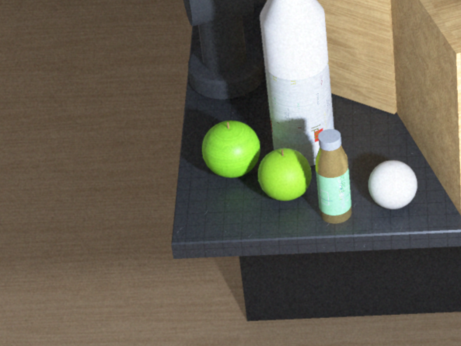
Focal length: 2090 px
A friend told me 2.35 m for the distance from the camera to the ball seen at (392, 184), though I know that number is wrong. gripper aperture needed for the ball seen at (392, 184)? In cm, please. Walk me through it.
Distance ≈ 283.7 cm
Opposite edges: (368, 184), (416, 184)
Size in the image = 416 - 368 = 48 px
Real size = distance * size in the image / focal length = 283.7 * 48 / 2090 = 6.5 cm
